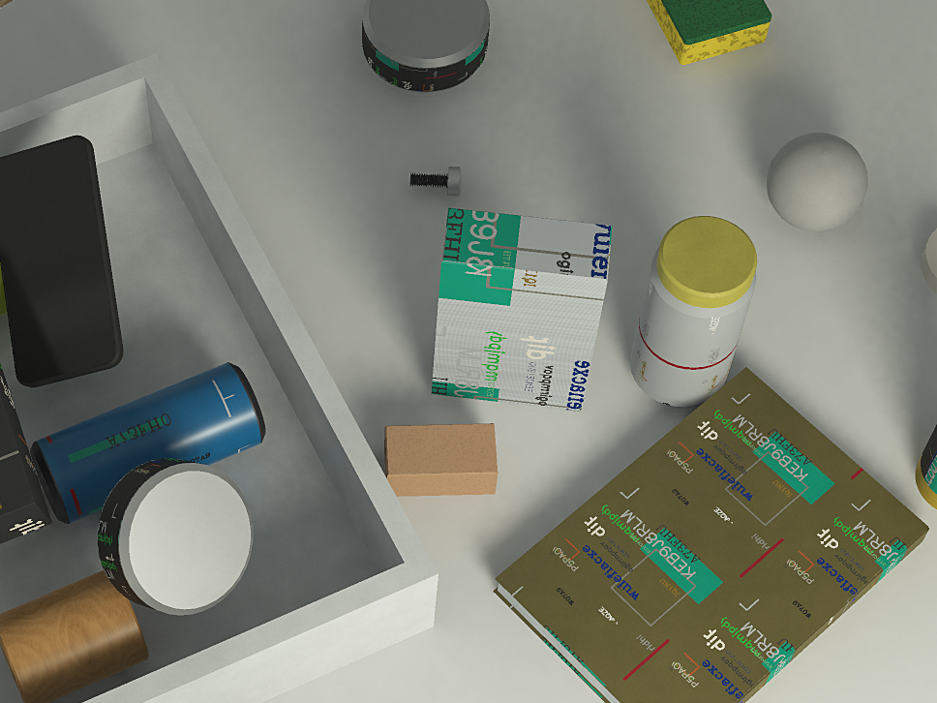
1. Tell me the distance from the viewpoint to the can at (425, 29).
The camera is 146 cm from the can at (425, 29).
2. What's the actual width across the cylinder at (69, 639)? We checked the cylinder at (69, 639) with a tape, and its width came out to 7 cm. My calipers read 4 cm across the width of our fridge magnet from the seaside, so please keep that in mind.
7 cm
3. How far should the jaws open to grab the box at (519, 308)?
9 cm wide.
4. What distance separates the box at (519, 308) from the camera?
That's 117 cm.
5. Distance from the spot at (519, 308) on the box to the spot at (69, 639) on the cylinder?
I get 29 cm.
